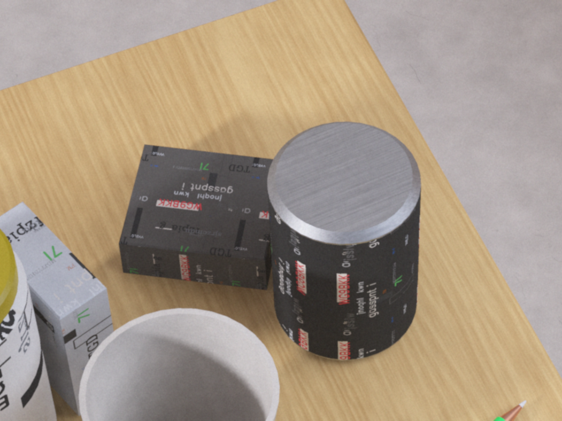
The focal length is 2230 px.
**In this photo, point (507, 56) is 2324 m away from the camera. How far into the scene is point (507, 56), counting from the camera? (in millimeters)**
I think there's been a mix-up: it looks like 2324 mm, not 2324 m.

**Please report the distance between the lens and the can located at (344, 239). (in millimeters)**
About 1050 mm

